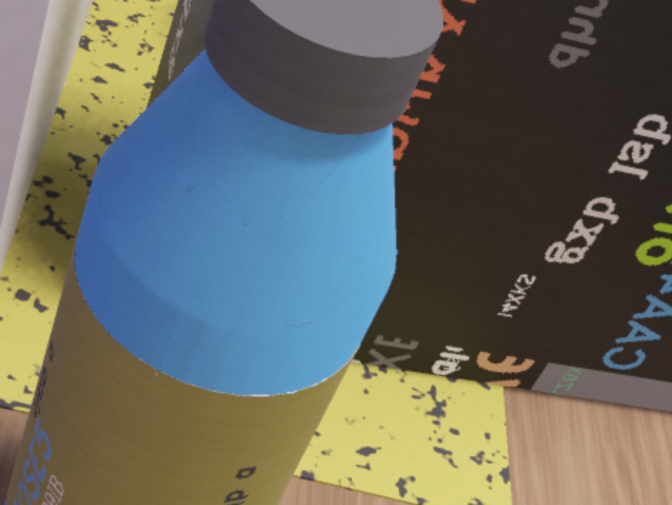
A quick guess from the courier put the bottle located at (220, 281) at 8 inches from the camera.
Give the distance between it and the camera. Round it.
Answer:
Approx. 7 inches
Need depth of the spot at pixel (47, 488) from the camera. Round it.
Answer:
Approx. 9 inches
